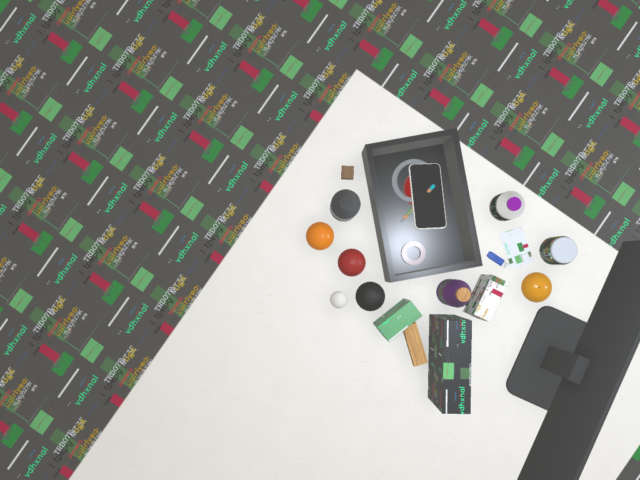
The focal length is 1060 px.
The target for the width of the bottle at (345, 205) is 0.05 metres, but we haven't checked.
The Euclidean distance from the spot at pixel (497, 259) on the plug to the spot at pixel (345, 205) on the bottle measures 0.42 metres.
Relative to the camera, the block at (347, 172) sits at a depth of 2.41 metres.
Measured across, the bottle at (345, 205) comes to 0.07 metres.
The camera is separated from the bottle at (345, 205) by 2.23 metres.
